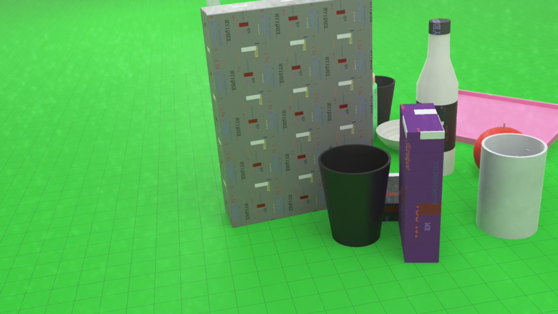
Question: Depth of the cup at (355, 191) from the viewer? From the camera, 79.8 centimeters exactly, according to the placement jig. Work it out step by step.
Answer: Distance = 79.8 cm (as stated)
No estimate is needed, so the answer is 79.8 cm.
